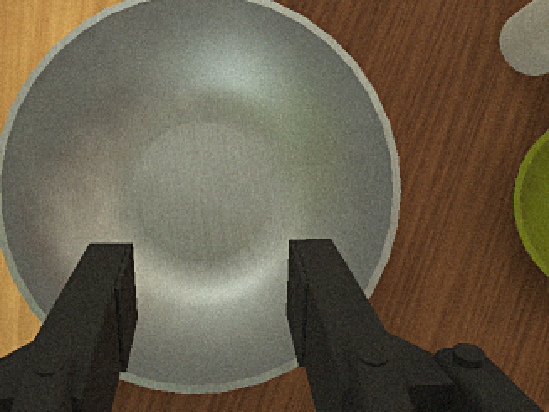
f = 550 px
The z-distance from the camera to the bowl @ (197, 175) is 24.7 centimetres.
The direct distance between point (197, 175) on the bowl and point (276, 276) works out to 5.7 centimetres.
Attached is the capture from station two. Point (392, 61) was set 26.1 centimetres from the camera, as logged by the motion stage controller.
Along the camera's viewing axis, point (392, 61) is 26.1 centimetres out.
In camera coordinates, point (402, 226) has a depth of 25.8 centimetres.
